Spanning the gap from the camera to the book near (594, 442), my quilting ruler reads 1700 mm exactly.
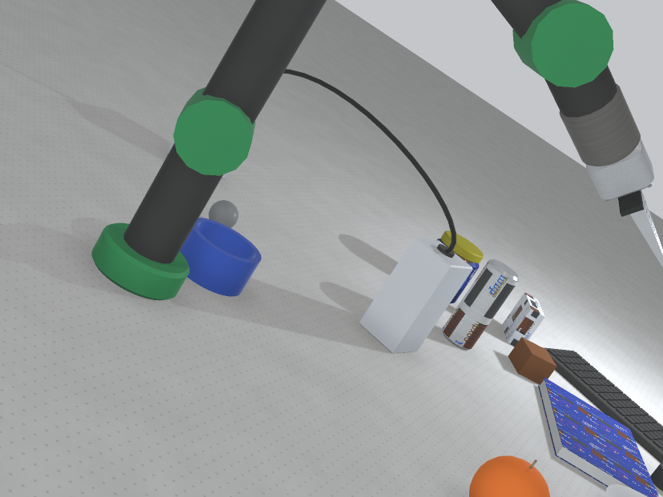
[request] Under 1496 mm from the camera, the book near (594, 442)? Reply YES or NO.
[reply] NO.
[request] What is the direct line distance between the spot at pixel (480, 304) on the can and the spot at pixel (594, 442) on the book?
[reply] Going straight from the spot at pixel (480, 304) on the can to the spot at pixel (594, 442) on the book covers 317 mm.
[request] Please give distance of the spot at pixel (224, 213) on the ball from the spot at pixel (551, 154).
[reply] The direct distance between the spot at pixel (224, 213) on the ball and the spot at pixel (551, 154) works out to 5244 mm.
